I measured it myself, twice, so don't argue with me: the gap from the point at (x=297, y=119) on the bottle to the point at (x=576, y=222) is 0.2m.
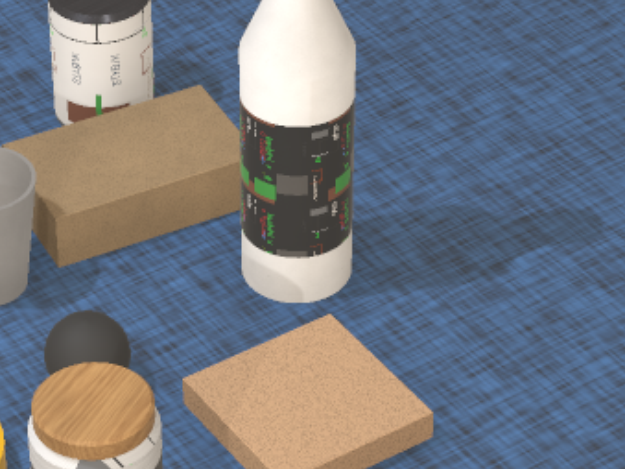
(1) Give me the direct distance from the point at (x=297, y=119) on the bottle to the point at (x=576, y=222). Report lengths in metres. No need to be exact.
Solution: 0.2m, as you mentioned.
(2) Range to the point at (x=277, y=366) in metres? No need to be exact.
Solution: That's 1.4m.
